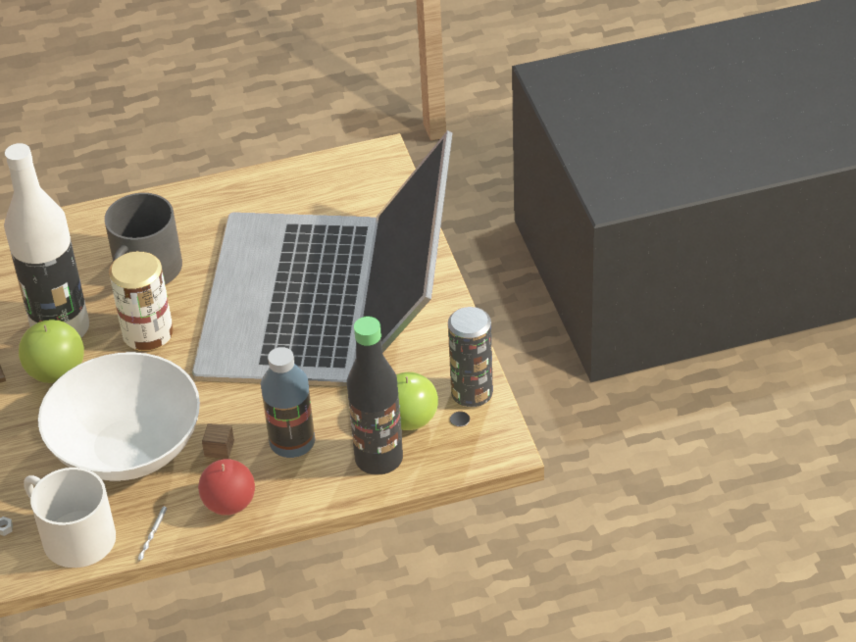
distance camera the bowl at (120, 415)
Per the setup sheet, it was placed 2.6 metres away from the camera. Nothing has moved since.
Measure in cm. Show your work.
Distance from the camera = 260.0 cm (as stated)
There's nothing to calculate: the depth is 260.0 cm.
